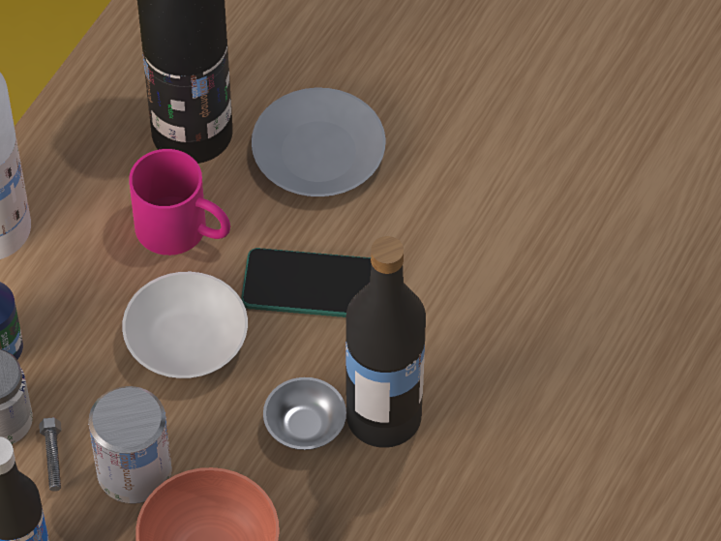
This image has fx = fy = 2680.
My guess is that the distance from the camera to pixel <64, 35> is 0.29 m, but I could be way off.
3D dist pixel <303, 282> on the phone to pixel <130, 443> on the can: 0.31 m
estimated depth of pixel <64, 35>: 4.03 m
